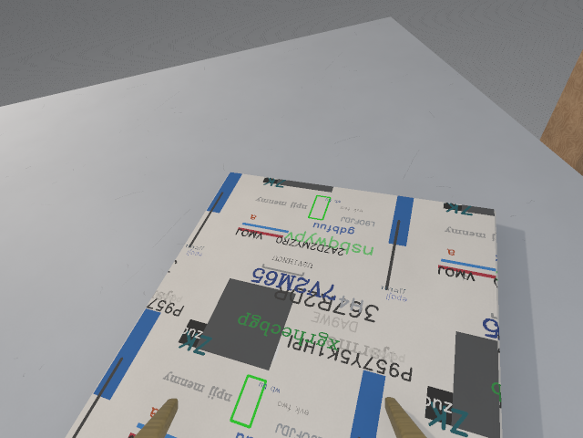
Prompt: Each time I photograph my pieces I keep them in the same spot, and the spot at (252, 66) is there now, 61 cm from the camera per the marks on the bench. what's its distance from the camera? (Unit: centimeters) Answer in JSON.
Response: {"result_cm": 61}

